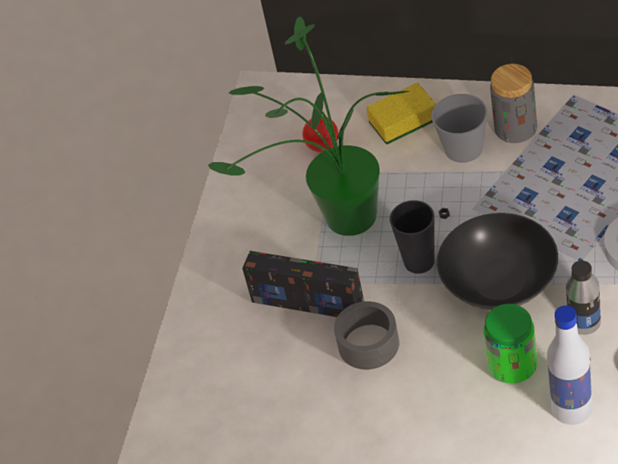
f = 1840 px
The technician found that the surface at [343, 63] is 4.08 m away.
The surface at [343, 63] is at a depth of 4.08 m.
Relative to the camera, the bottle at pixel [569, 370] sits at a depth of 3.03 m.
